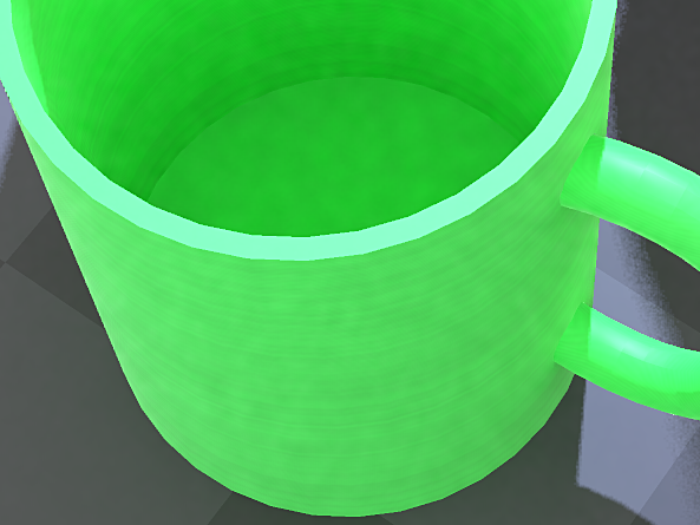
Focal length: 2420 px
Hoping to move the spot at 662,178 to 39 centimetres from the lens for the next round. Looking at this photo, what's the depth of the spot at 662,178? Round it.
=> approximately 30 centimetres
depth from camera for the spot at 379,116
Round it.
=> approximately 40 centimetres
